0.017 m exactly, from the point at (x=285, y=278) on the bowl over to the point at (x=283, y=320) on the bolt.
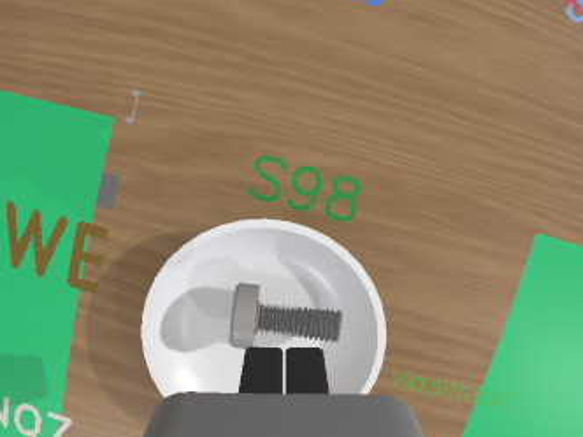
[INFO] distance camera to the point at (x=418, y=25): 0.172 m
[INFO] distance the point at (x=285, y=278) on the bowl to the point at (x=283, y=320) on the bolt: 0.017 m
